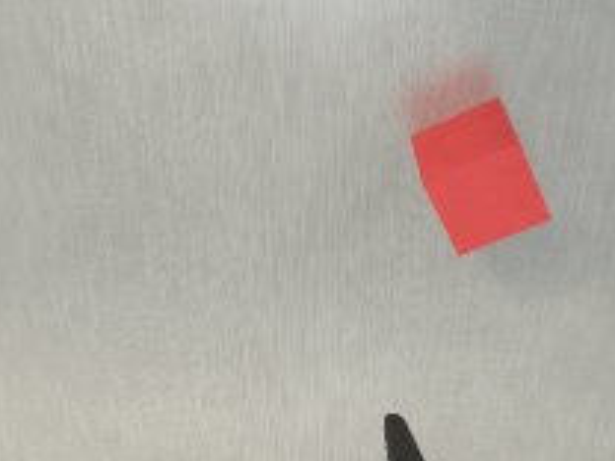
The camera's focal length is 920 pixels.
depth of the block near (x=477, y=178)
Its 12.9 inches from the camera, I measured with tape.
12.9 inches, as you mentioned.
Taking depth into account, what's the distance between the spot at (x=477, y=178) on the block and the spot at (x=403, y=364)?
Straight line: 4.9 inches.
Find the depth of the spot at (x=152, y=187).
14.4 inches.
